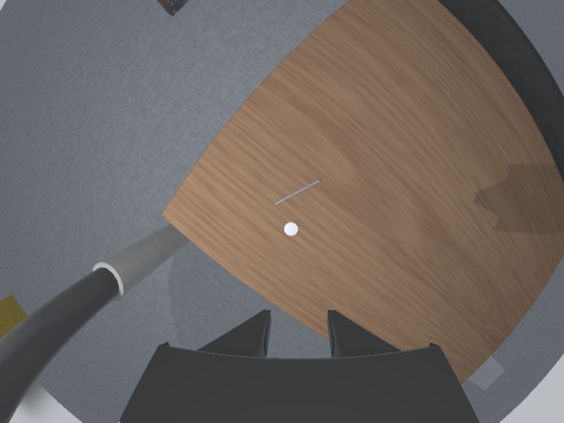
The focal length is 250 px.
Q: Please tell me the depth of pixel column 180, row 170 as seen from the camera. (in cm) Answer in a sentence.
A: The camera is 128.5 cm from pixel column 180, row 170.
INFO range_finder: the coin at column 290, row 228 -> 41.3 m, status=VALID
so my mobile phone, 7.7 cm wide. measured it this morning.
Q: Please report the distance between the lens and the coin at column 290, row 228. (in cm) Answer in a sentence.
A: It looks closer to 41.3 cm, so I'd double-check that 41.3 m.
